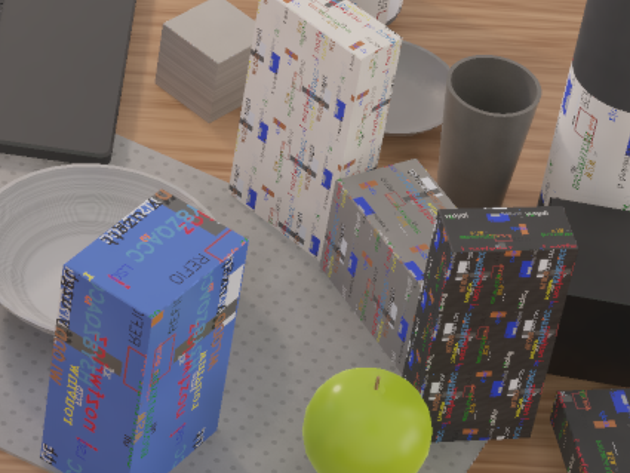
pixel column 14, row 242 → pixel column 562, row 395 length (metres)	0.38
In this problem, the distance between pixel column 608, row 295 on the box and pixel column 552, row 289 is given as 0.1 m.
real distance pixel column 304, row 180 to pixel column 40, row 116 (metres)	0.2
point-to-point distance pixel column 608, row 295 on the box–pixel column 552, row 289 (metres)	0.1
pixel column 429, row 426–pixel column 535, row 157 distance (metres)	0.35
